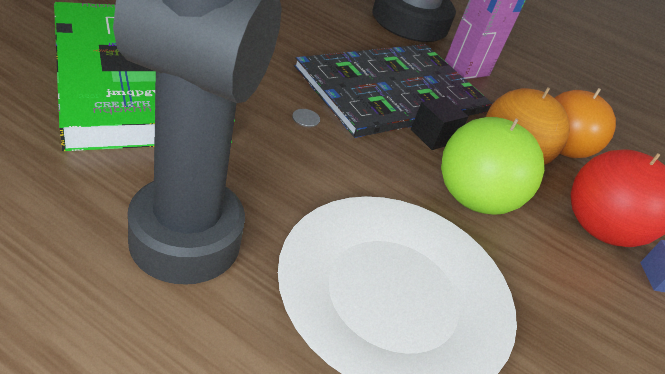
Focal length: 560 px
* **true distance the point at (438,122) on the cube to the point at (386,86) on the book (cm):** 9
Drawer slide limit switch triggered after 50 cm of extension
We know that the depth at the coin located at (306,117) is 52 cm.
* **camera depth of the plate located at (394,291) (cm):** 39
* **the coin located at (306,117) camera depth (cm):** 52
